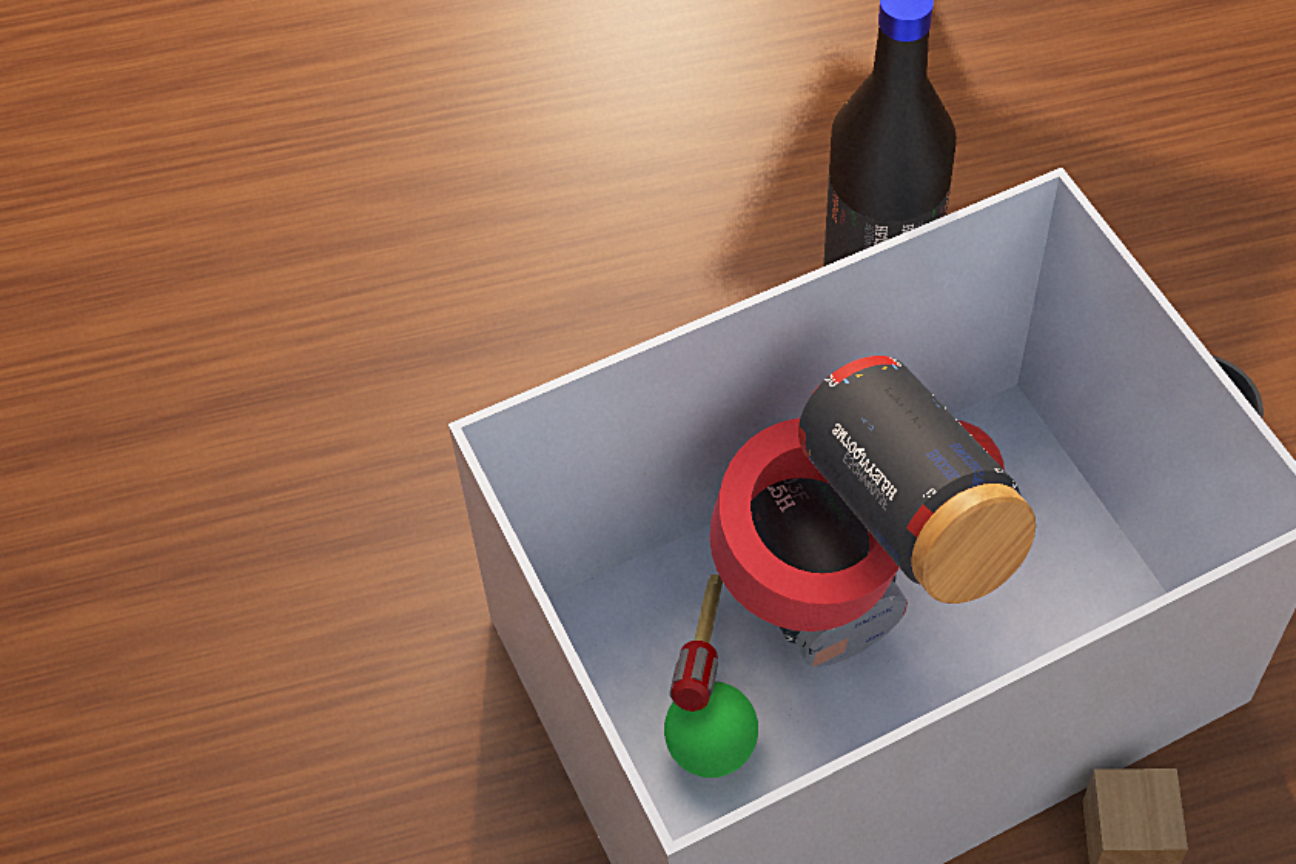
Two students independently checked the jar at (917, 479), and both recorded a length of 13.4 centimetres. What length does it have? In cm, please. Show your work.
Physical size ≈ 13.4 cm, as given
Answer: 13.4 cm
